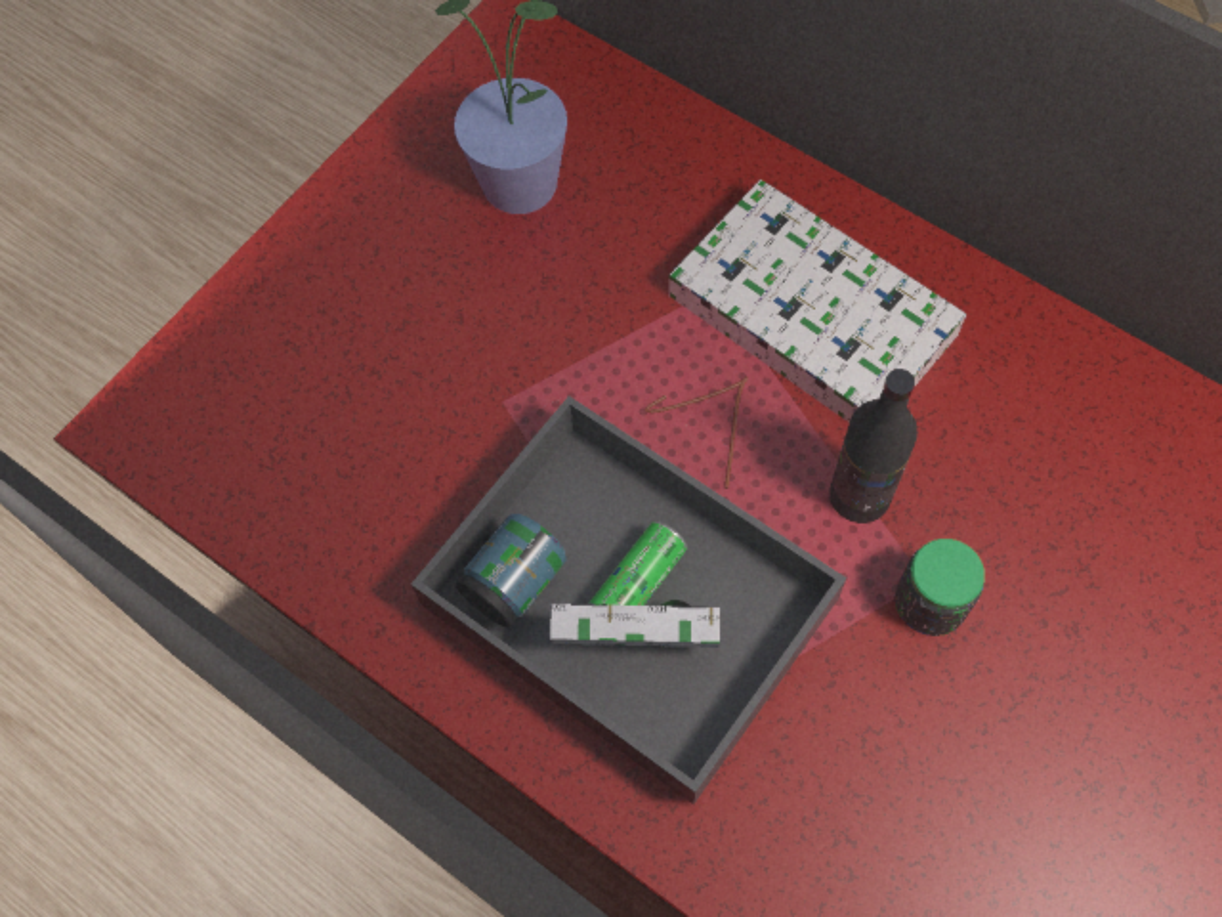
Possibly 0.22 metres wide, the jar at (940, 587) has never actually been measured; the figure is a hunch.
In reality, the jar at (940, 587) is 0.08 metres wide.
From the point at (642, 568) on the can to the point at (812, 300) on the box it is 0.42 metres.
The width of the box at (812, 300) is 0.2 metres.
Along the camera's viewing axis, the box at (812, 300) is 1.74 metres out.
